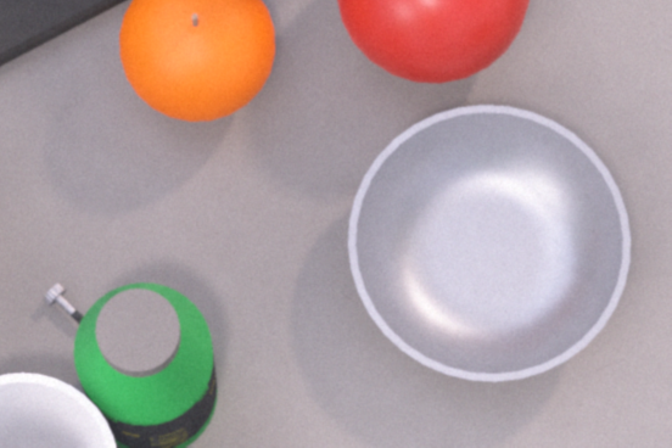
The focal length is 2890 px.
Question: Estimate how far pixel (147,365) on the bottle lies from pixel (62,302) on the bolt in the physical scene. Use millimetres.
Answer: 149 mm

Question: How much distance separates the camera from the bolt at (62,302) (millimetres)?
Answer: 1170 mm

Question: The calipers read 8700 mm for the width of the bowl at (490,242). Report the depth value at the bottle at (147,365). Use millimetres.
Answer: 1028 mm

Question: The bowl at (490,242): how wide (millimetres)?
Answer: 8700 mm can't be right. It looks like about 112 mm.

